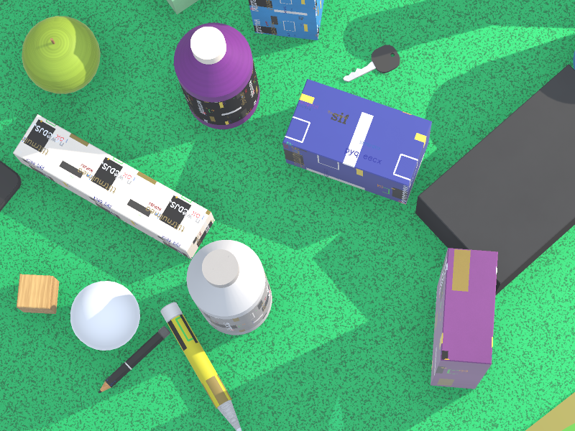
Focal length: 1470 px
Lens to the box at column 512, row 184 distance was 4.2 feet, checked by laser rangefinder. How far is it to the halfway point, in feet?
2.1 feet

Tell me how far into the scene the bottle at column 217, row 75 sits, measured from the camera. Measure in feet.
4.1 feet

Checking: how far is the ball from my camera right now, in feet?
4.2 feet

